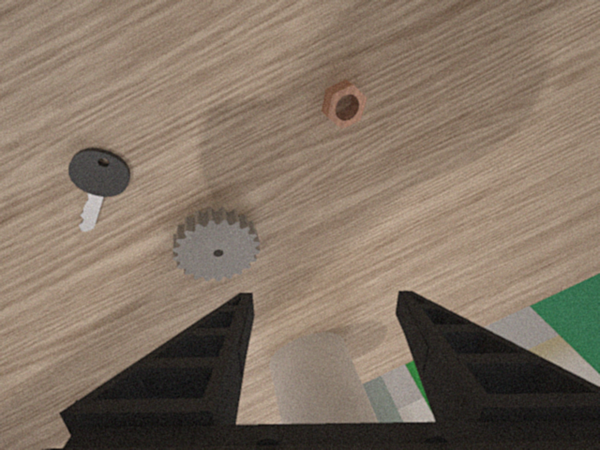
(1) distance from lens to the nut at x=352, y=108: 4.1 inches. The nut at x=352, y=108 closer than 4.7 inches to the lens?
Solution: yep
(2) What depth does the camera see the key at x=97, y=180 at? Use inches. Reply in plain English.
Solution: Seen from the camera, the key at x=97, y=180 lies at a depth of 3.8 inches.
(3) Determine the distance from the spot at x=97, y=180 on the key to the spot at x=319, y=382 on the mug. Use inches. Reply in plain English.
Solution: The segment joining the spot at x=97, y=180 on the key and the spot at x=319, y=382 on the mug has a length of 6.4 inches.
